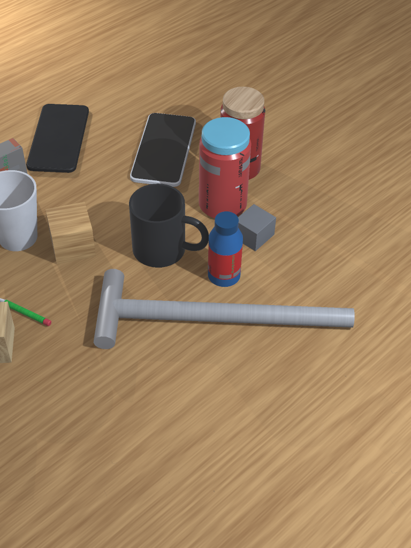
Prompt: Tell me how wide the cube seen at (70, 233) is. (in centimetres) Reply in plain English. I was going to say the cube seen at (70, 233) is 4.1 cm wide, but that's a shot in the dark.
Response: Close to 5.4 cm.

